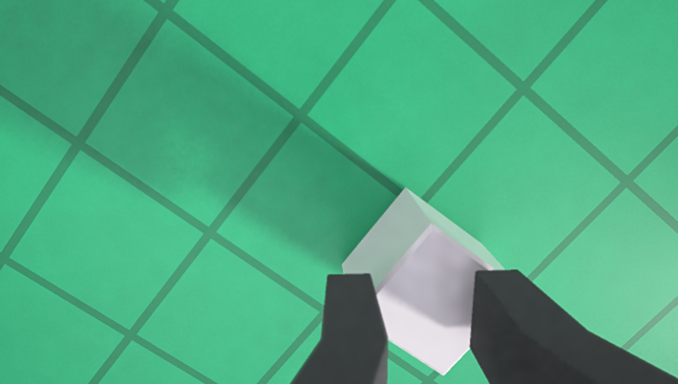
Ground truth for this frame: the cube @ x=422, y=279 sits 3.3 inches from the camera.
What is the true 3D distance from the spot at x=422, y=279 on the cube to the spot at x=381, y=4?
2.1 inches
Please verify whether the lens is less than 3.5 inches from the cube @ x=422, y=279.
Yes
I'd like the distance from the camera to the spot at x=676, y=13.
3.8 inches
